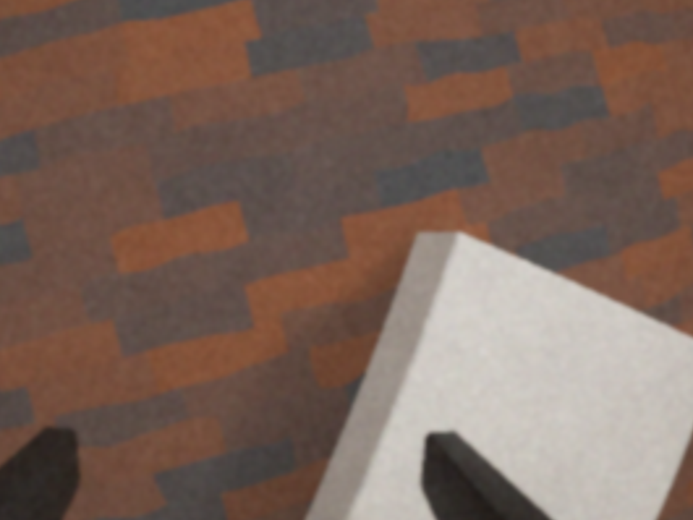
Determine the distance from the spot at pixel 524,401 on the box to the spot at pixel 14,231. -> 5.8in
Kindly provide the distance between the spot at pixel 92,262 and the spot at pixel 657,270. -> 7.5in
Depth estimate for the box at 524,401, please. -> 6.5in
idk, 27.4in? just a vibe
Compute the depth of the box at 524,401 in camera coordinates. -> 6.5in
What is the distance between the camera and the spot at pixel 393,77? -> 7.2in
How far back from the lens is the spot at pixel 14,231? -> 6.1in
